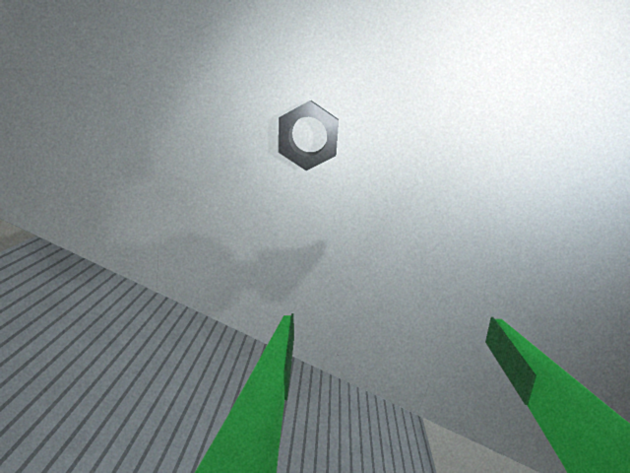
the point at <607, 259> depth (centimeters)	28.1
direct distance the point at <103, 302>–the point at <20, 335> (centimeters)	15.3
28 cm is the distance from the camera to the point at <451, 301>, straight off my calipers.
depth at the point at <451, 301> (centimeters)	28
